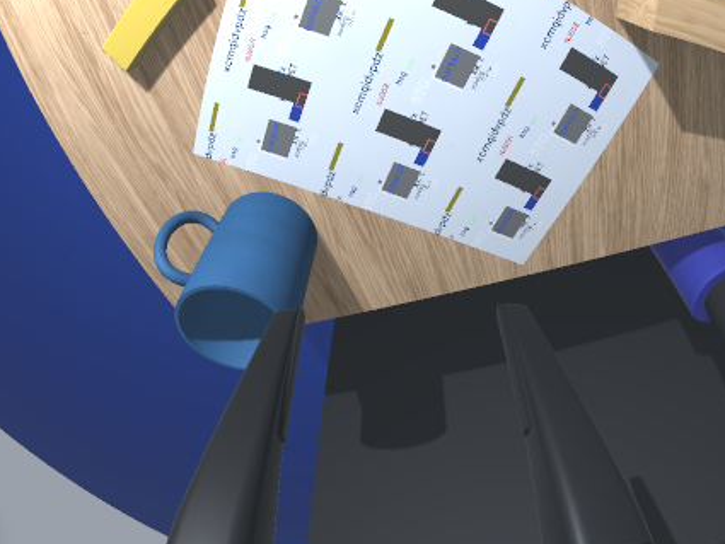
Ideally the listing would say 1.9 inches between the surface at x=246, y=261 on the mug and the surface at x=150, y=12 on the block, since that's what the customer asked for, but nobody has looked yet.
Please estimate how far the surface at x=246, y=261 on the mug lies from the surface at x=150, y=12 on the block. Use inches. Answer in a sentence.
The direct distance between the surface at x=246, y=261 on the mug and the surface at x=150, y=12 on the block works out to 7.3 inches.

